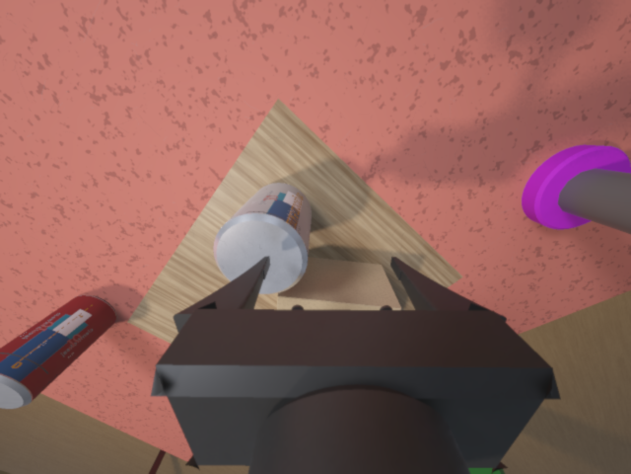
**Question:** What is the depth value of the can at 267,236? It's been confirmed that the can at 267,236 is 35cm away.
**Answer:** It's 35cm away.

